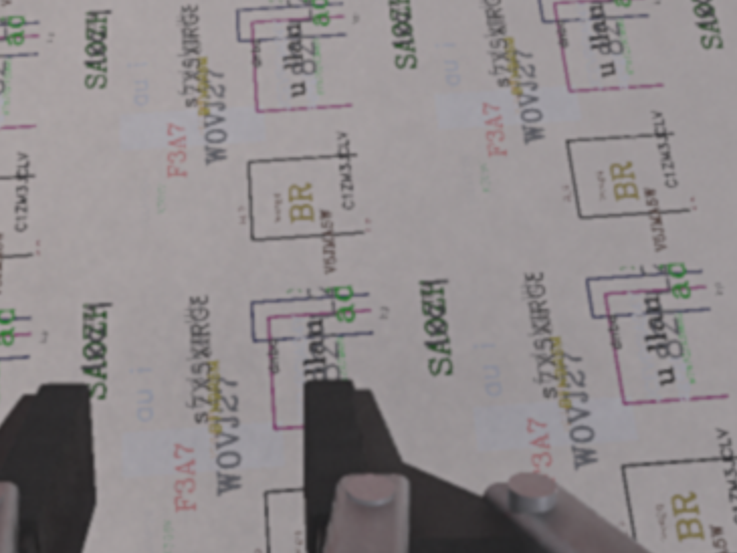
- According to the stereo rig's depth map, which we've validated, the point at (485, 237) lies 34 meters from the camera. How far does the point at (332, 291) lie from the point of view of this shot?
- ~0.188 meters
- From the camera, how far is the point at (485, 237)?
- 34 meters can't be right. It looks like about 0.192 meters.
